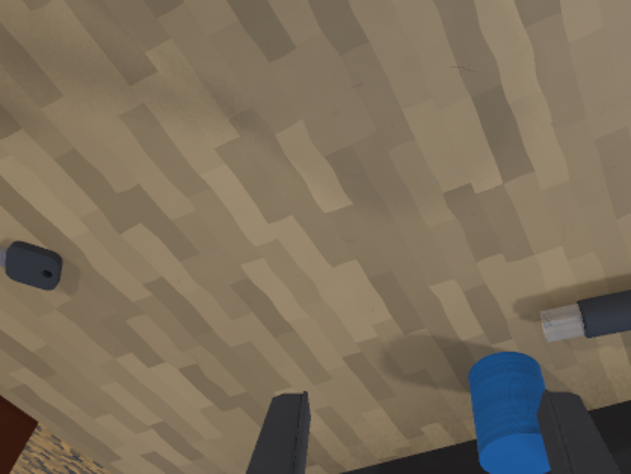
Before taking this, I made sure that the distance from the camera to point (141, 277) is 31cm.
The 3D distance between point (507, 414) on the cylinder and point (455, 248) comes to 9.4cm.
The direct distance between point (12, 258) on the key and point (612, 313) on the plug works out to 30.5cm.
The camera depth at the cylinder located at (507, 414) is 28.5cm.
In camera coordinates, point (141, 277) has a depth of 31cm.
